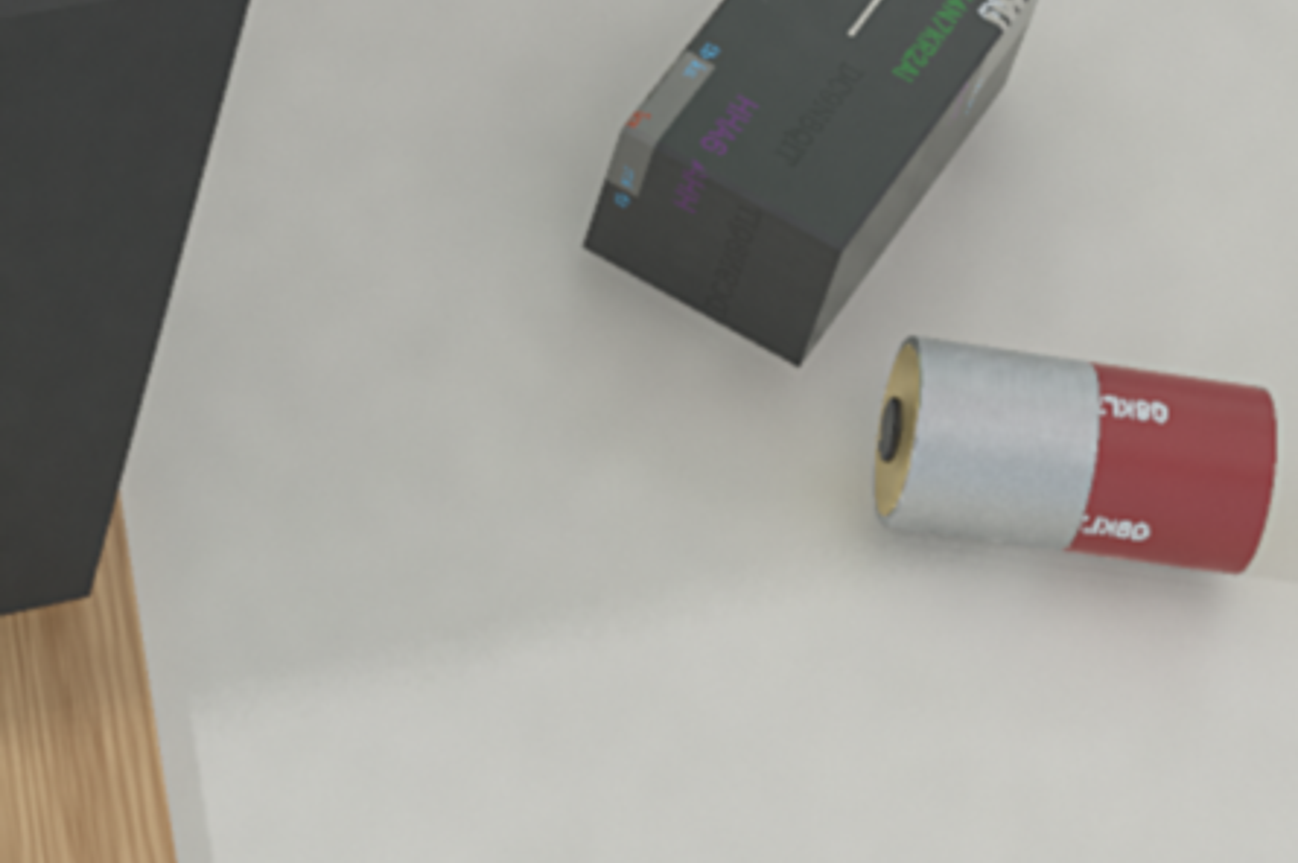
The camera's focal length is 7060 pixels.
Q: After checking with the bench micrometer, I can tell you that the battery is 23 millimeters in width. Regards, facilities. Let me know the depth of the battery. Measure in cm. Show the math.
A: True span ~ 2.3 cm (from the question)
Edges: (1063, 548), (1089, 363)
Span in the image = sqrt((1089 - 1063)**2 + (548 - 363)**2) = 187 px
Distance from the camera = focal length * true span / span in the image = 7060 * 2.3 / 187 = 86.8 cm
